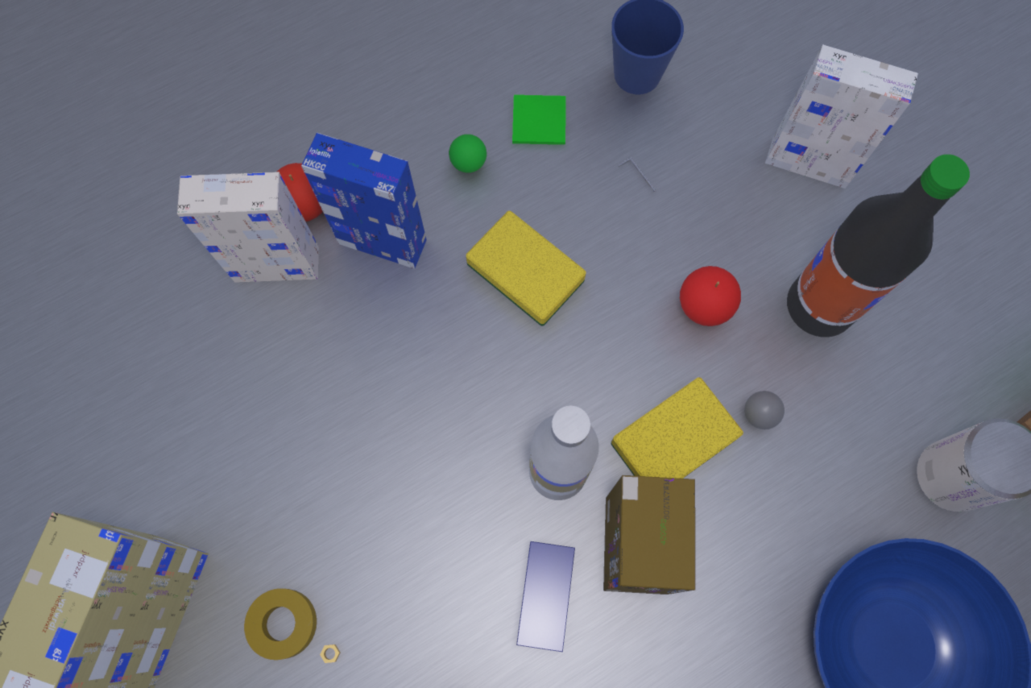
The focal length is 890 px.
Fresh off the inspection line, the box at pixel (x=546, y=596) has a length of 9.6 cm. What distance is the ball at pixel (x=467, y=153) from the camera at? 97.9 cm
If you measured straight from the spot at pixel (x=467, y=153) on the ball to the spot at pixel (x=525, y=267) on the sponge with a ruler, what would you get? 14.5 cm
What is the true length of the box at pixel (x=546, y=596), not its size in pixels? 9.6 cm
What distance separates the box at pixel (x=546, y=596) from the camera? 85.3 cm
